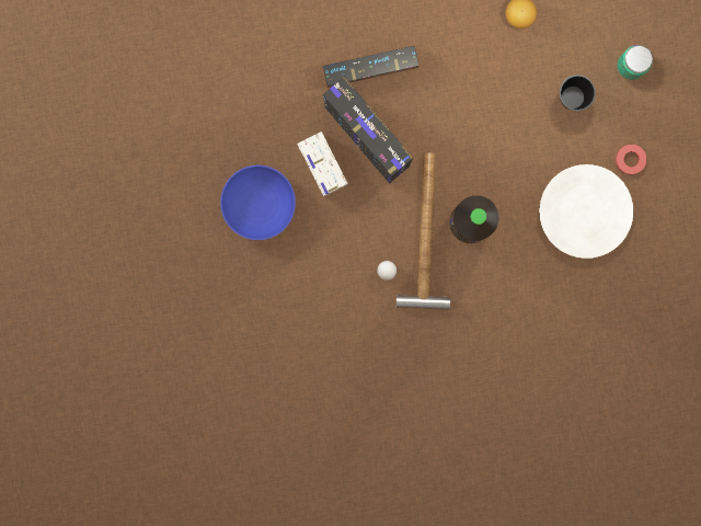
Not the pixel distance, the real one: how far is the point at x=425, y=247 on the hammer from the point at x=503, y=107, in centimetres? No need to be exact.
About 33 cm

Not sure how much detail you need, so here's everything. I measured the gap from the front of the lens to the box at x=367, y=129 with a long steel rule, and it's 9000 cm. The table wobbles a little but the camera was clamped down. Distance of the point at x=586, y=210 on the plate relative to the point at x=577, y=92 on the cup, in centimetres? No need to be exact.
About 24 cm

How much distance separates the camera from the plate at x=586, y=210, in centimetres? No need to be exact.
About 494 cm

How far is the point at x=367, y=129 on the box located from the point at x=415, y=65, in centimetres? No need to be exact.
About 31 cm

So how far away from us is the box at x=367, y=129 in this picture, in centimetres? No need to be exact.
That 9000 cm doesn't fit this picture. I'd estimate 466 cm.

